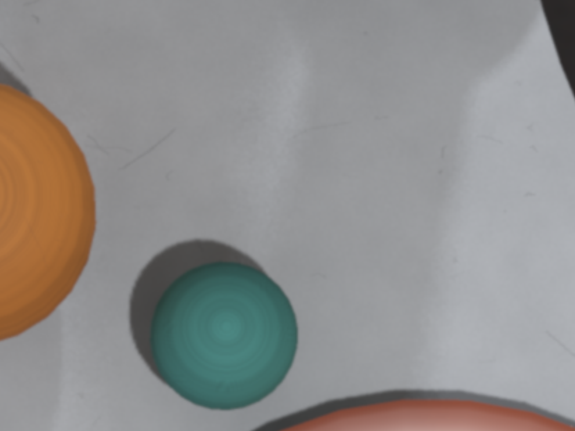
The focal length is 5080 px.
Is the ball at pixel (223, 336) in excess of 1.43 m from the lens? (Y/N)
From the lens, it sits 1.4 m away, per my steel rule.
N

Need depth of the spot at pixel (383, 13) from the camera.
Approximately 1.46 m

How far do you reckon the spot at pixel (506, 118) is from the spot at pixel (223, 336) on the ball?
Approximately 0.11 m

